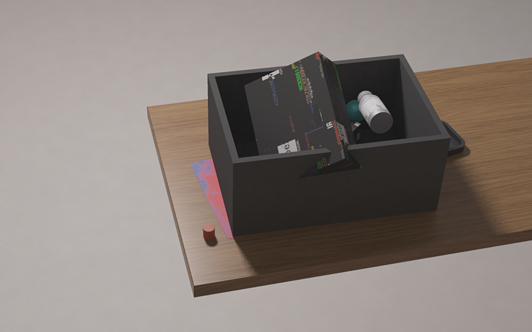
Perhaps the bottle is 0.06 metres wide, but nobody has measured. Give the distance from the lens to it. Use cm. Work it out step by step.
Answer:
Real size ≈ 4.2 cm
Opposite edges: (364, 118), (383, 105)
Apparent size = √((383 - 364)² + (118 - 105)²) = 23 px
Focal length ≈ 960 px
Distance = focal length × real size / apparent size = 960 × 4.2 / 23 = 175.3 cm
